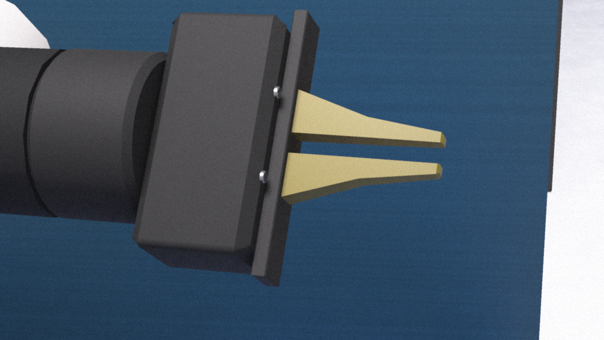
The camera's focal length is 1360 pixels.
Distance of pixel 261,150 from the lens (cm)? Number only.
51.5
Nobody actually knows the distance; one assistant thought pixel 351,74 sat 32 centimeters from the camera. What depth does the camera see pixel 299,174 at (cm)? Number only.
51.8
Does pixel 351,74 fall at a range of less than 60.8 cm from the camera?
No
